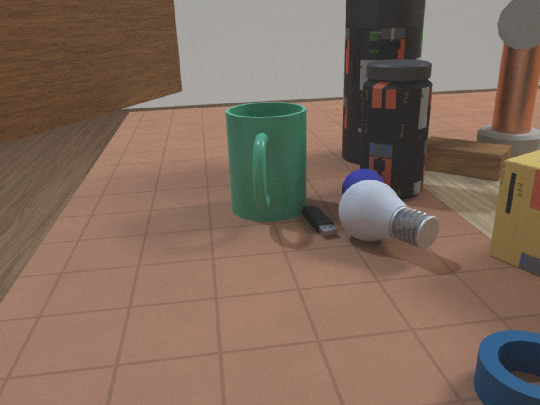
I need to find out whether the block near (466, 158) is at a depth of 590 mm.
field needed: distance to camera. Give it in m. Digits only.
0.519

